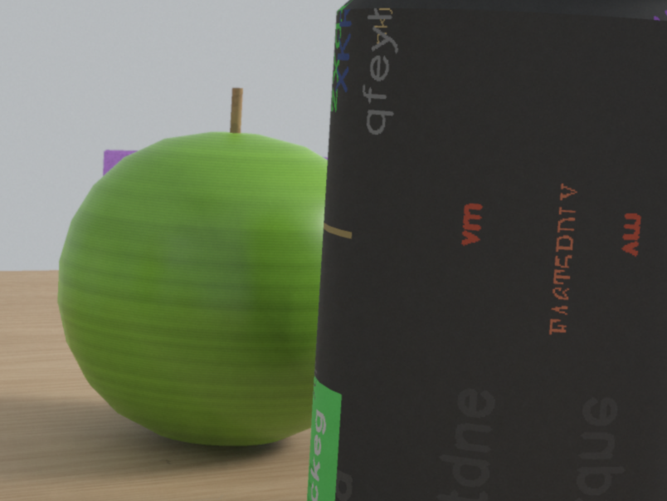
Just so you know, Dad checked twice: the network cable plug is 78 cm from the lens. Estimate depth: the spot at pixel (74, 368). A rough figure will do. 43 cm
